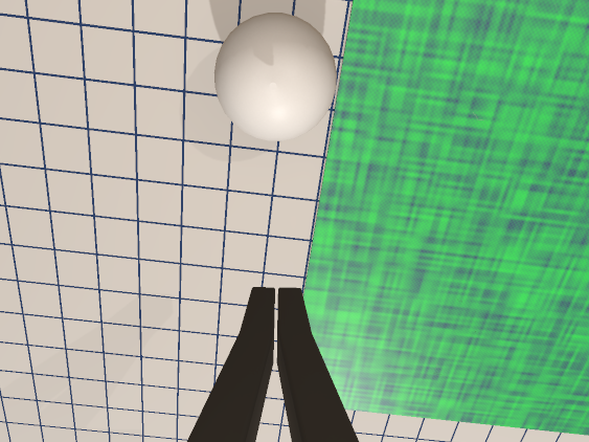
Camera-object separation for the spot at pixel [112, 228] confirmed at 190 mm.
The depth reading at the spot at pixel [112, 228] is 190 mm.
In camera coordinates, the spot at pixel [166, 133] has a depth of 172 mm.
